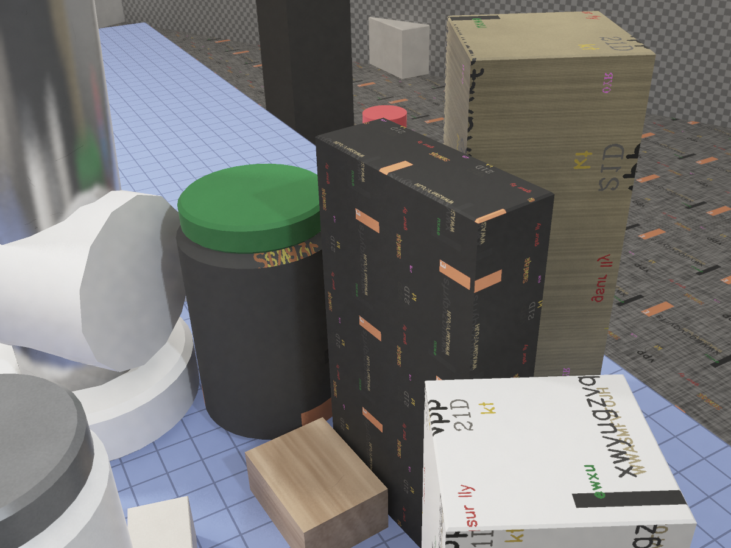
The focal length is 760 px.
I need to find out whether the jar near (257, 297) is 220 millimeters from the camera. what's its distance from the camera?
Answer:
roughly 364 millimeters
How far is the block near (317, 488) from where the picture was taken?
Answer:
roughly 354 millimeters
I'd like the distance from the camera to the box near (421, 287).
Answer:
roughly 282 millimeters
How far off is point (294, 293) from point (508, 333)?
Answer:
roughly 126 millimeters
